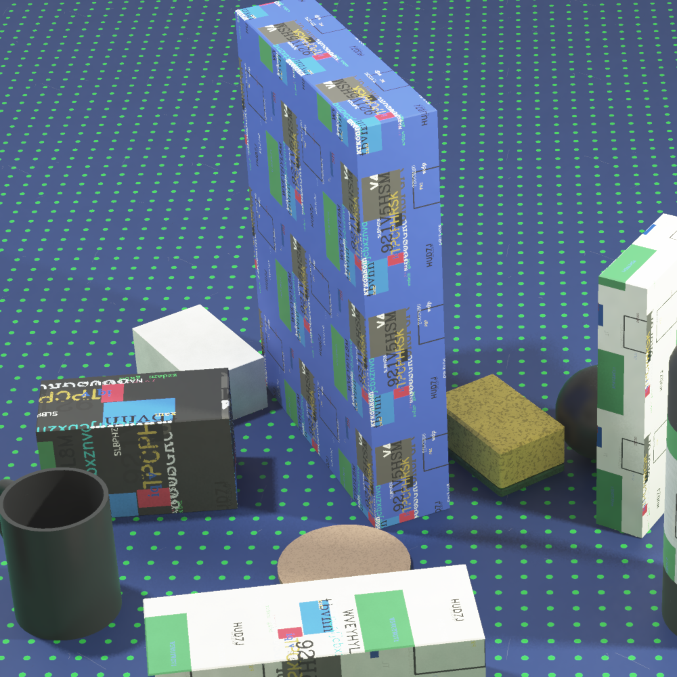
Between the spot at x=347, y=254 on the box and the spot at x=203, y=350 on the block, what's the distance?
Approx. 0.24 meters

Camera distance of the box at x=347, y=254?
Approx. 1.48 meters

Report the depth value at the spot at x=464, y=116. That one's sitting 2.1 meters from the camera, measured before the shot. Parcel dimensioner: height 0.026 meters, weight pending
2.1 meters

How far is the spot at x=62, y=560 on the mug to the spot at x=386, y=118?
Approx. 0.34 meters

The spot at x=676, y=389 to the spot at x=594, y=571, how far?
Approx. 0.19 meters

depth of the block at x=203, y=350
Approx. 1.7 meters

